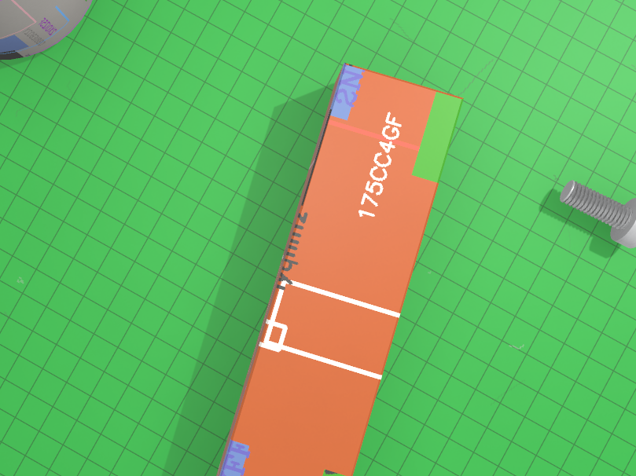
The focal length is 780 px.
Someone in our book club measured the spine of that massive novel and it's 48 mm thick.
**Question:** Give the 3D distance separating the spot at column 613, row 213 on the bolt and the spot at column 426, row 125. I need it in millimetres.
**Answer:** 88

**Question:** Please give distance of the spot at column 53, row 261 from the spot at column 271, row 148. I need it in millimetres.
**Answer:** 100

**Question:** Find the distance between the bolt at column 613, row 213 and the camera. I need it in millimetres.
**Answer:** 314

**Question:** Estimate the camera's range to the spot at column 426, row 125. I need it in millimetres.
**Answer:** 283

